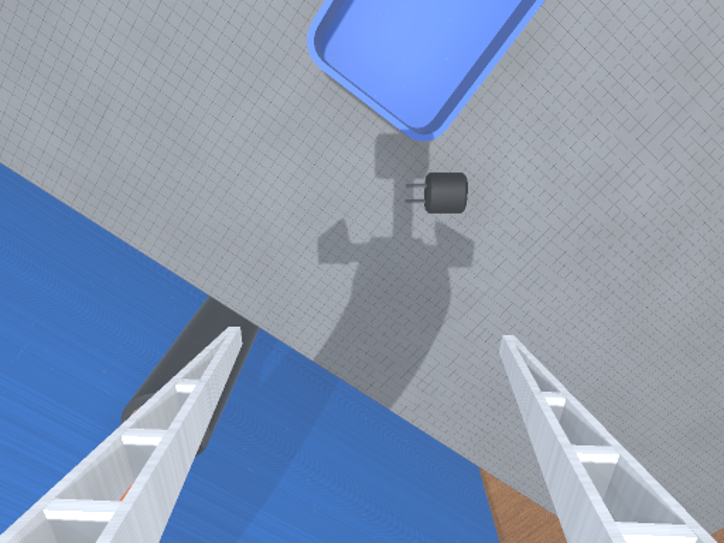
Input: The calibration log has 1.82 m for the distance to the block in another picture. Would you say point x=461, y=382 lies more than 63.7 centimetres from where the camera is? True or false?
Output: False
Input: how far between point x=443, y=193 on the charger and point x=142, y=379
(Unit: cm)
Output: About 44.4 centimetres apart.
